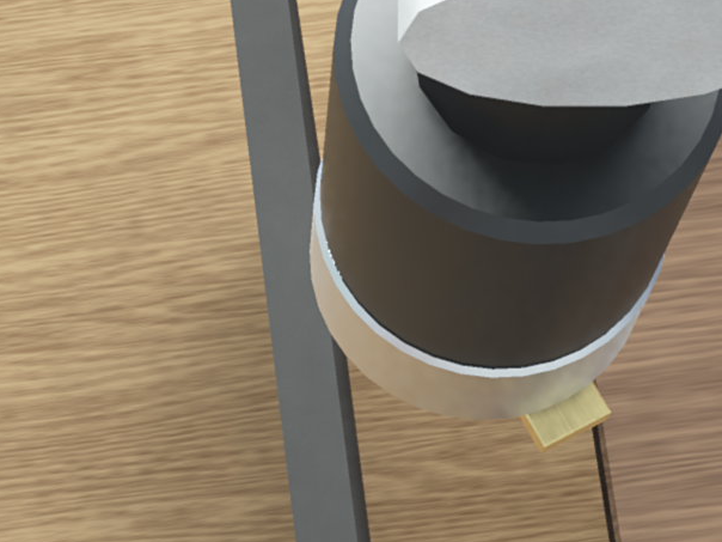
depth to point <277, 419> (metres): 1.604
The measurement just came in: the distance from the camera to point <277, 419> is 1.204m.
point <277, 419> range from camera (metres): 1.204
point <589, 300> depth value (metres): 0.333
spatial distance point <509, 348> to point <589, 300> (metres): 0.018
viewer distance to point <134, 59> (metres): 1.256
